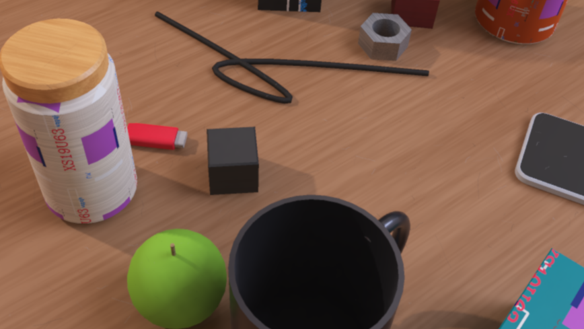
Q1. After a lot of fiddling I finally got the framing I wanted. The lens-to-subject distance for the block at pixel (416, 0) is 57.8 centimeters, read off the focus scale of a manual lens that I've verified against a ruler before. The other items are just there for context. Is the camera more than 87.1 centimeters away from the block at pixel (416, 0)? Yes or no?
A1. No.

